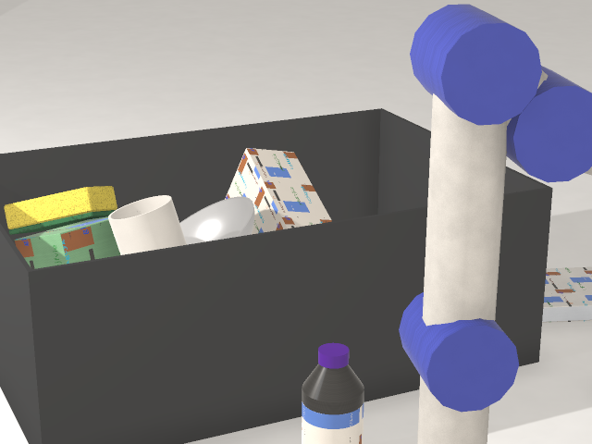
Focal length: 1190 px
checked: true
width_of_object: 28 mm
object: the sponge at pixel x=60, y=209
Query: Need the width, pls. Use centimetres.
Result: The physical width of the sponge at pixel x=60, y=209 comes out to 2.8cm.
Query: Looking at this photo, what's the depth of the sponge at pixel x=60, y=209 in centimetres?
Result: The distance from the camera to the sponge at pixel x=60, y=209 is 105.8cm.
